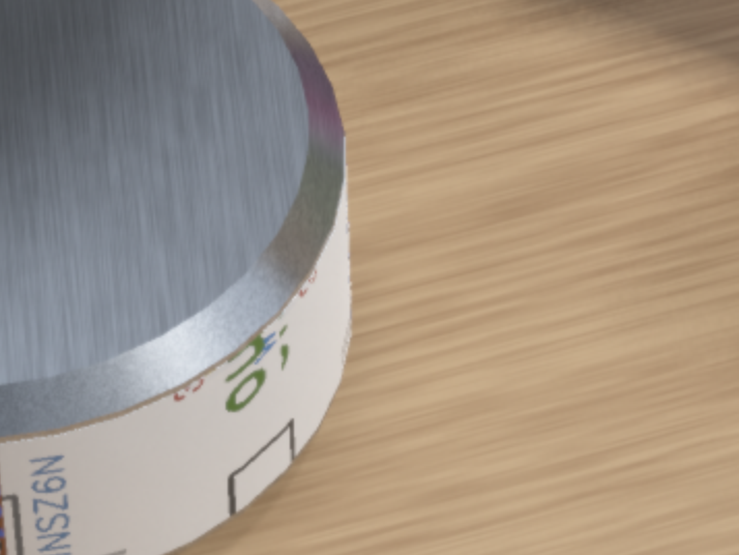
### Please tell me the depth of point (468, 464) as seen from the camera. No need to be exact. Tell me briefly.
Roughly 71 centimeters.

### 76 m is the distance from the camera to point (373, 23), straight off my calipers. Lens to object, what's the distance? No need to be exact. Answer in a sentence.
It looks closer to 76 centimeters, so I'd double-check that 76 m.

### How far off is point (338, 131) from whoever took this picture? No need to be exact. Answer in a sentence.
It's 70 centimeters away.

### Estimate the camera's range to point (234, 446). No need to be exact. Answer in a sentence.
Its depth is about 69 centimeters.

